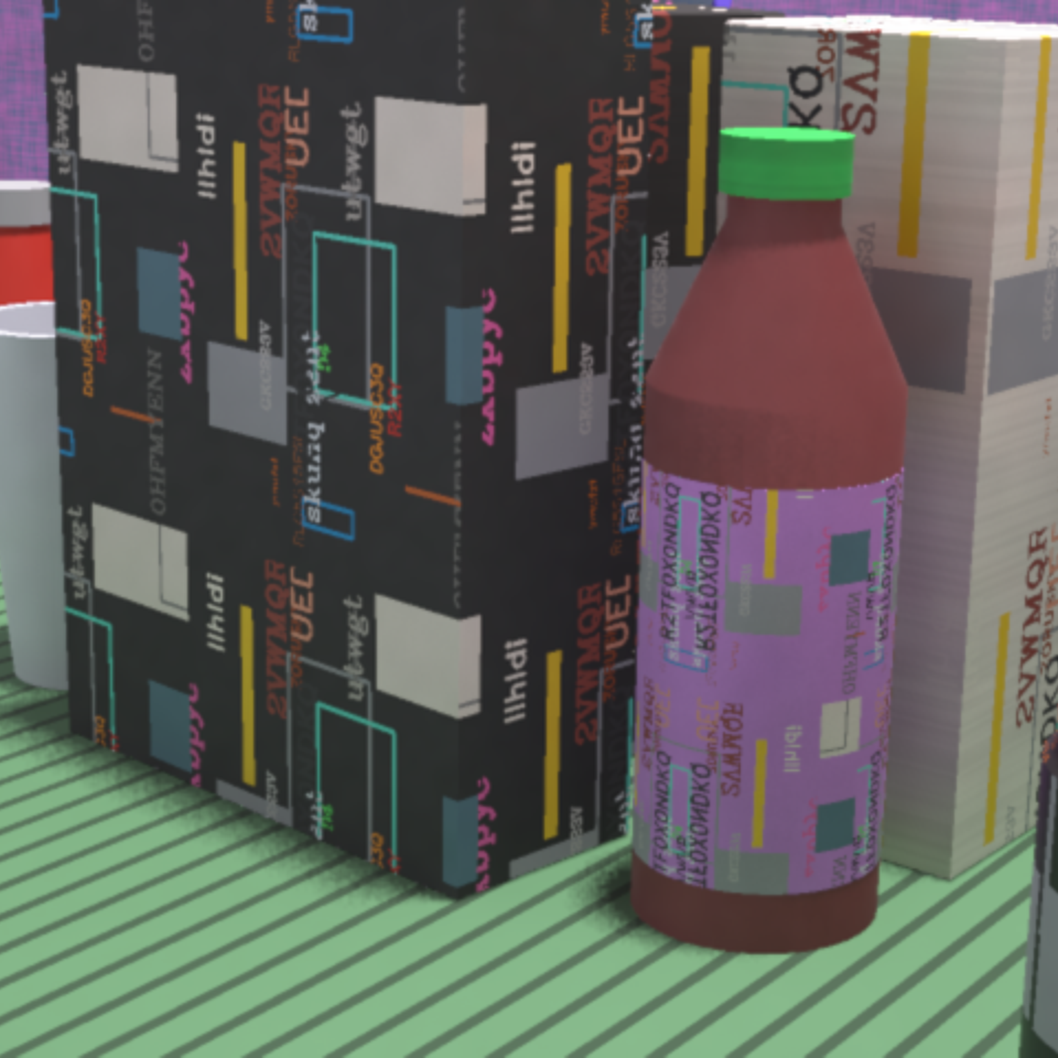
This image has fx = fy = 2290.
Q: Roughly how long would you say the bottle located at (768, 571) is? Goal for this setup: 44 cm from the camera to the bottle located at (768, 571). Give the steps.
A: Distance ≈ 51.2 cm
Endpoints: (748, 953), (790, 128)
Size in pixels = √((790 − 748)² + (953 − 128)²) = 826 px
Real size = distance × size in pixels ÷ focal length = 51.2 × 826 ÷ 2290 = 18.5 cm
